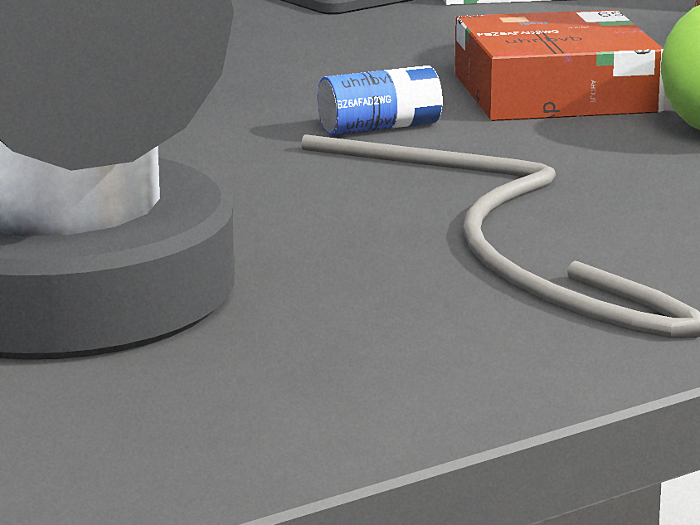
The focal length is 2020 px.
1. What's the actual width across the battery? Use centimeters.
2.6 cm.
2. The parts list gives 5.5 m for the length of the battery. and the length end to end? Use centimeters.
Roughly 5.5 cm. The 5.5 m figure must have the wrong number or unit.
